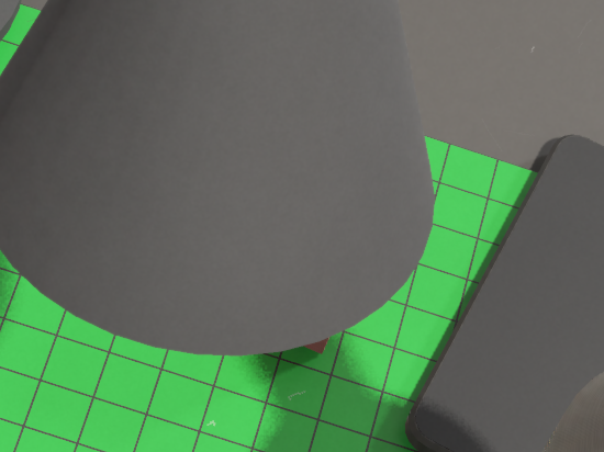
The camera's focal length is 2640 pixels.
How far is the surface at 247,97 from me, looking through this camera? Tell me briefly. In camera coordinates, the surface at 247,97 has a depth of 49.8 centimetres.
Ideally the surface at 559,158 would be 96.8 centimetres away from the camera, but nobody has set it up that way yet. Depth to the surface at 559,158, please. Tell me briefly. The distance from the camera to the surface at 559,158 is 90.7 centimetres.
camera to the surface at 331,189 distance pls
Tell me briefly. Seen from the camera, the surface at 331,189 lies at a depth of 51.7 centimetres.
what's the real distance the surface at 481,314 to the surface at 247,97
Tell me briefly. As the crow flies, the surface at 481,314 to the surface at 247,97 is 37.7 centimetres.
